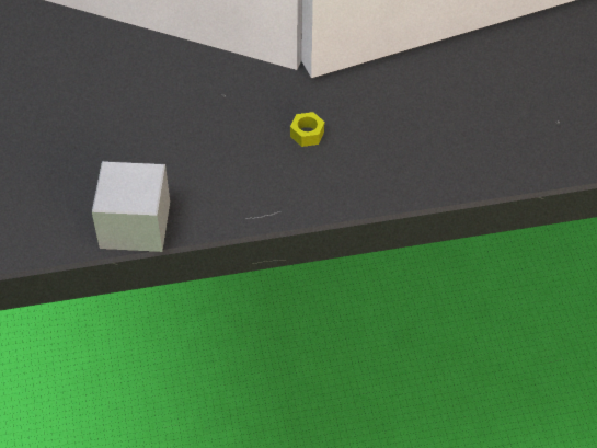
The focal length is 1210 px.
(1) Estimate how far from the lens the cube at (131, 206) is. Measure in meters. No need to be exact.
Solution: 0.58
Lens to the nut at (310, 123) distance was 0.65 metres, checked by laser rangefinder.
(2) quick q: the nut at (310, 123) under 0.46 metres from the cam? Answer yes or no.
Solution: no
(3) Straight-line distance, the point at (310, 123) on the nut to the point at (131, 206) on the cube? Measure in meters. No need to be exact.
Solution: 0.12
